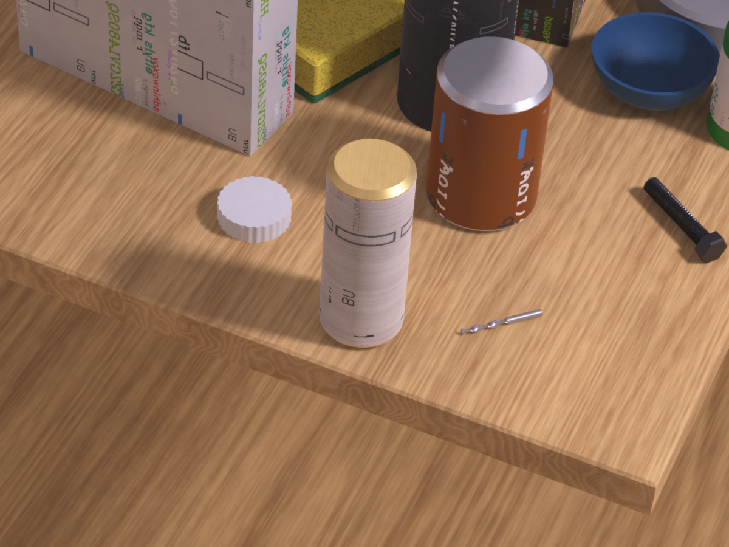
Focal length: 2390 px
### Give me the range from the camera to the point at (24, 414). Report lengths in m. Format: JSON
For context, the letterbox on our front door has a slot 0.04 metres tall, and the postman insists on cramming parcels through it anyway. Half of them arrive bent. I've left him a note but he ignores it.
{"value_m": 2.48}

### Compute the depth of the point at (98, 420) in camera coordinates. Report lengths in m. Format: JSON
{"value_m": 2.48}

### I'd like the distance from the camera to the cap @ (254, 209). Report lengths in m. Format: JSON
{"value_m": 1.55}

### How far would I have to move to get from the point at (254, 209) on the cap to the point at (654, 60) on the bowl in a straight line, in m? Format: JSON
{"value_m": 0.33}

